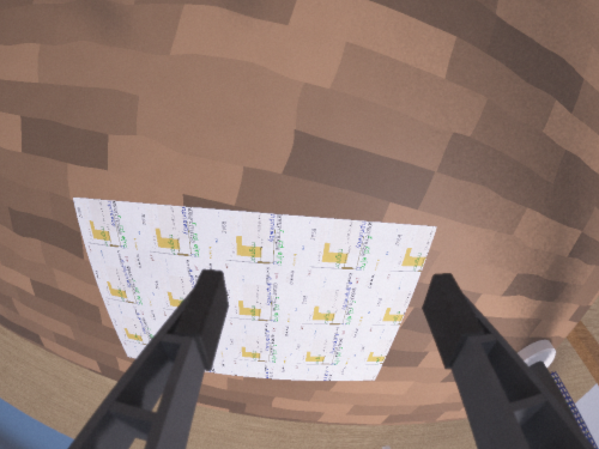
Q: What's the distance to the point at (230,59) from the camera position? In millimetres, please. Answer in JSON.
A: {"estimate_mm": 165}
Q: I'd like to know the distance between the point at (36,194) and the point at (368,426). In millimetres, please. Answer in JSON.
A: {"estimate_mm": 2408}
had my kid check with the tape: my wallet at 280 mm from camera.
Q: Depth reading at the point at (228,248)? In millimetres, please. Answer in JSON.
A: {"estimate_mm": 231}
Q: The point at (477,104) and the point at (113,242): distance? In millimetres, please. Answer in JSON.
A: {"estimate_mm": 302}
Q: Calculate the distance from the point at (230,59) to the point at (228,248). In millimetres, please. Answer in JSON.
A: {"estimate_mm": 136}
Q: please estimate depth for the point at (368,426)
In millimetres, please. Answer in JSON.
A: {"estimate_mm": 1912}
